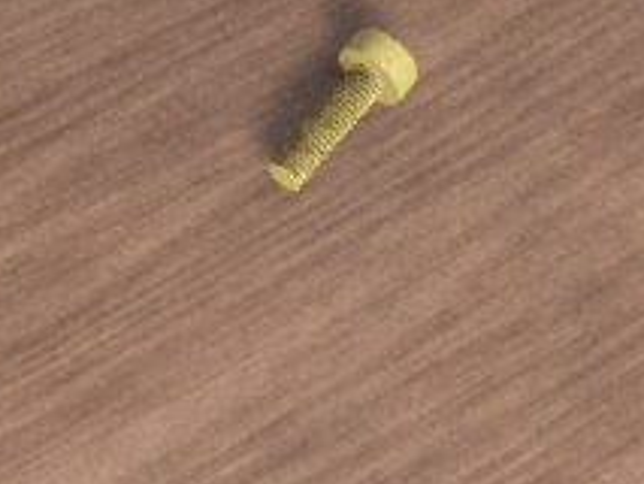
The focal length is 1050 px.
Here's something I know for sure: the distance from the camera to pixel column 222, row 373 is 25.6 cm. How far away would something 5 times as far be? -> 128 cm.
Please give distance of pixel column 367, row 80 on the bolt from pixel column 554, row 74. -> Roughly 5.7 cm.
